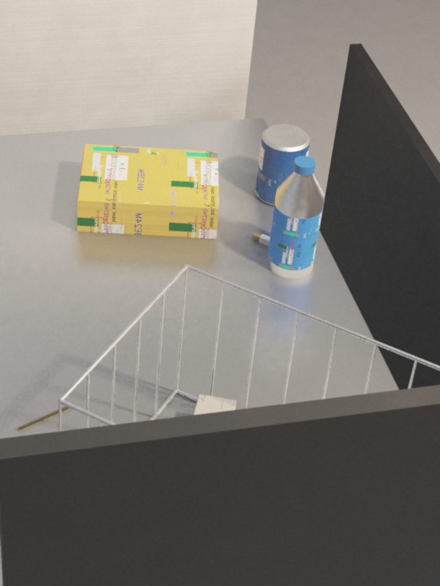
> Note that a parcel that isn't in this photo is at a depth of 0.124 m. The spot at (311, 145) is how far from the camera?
It's roughly 3.24 m from the lens.
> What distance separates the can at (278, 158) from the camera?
The can at (278, 158) sits about 1.909 m away.
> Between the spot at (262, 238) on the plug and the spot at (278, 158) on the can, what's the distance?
That's roughly 0.128 m.
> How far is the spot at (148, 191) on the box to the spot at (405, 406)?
I get 0.962 m.
